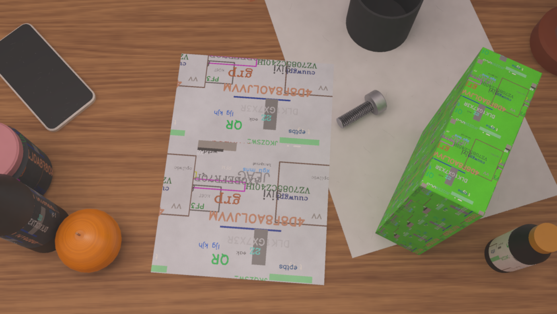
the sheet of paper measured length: 296 mm
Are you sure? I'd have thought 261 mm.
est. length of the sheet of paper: 296 mm
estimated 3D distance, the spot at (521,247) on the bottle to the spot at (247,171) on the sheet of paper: 333 mm
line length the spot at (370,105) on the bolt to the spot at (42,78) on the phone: 436 mm
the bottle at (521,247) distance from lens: 602 mm
